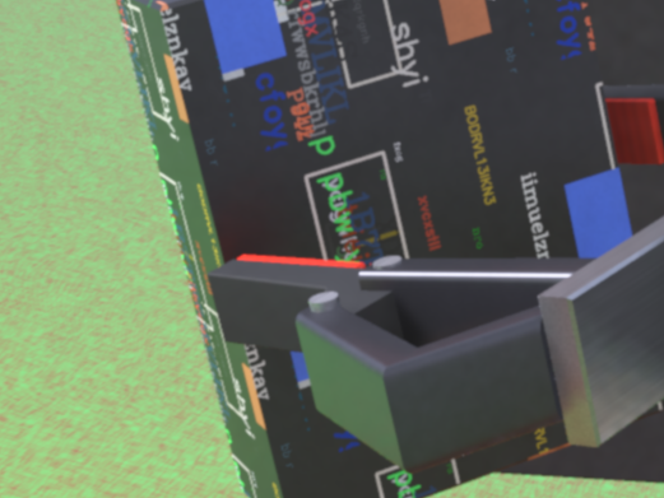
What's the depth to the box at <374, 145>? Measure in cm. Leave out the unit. 40.6
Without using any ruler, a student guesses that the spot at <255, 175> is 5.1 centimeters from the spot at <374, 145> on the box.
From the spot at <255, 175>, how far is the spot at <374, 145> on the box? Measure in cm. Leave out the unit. 2.2
